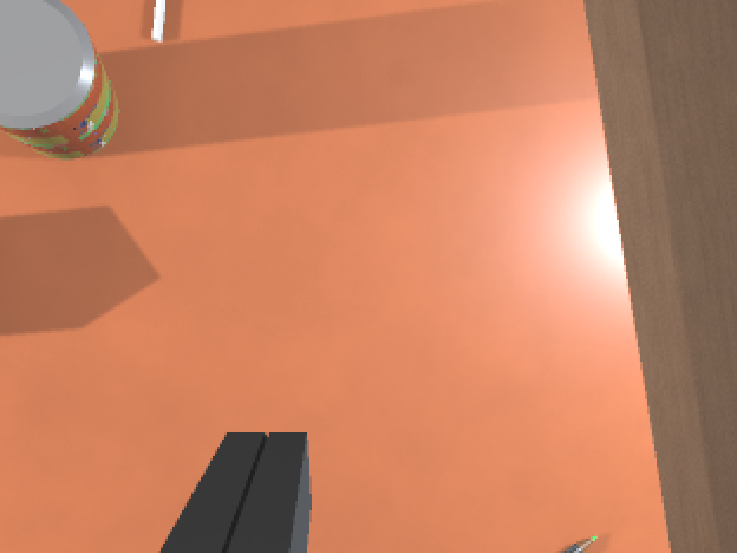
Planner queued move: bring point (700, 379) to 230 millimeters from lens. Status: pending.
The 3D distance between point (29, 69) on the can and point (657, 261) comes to 1354 millimeters.
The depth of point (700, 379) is 1514 millimeters.
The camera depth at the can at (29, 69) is 309 millimeters.
